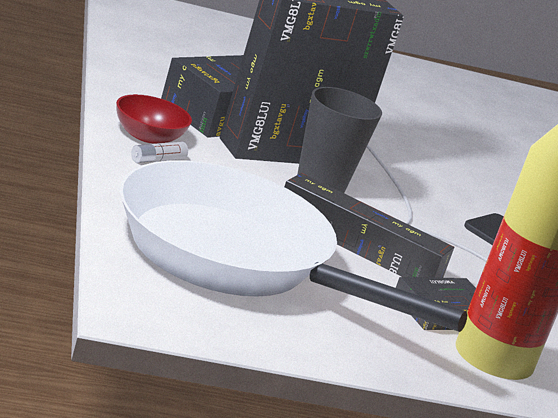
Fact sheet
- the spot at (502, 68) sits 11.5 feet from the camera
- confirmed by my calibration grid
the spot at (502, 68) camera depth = 11.5 feet
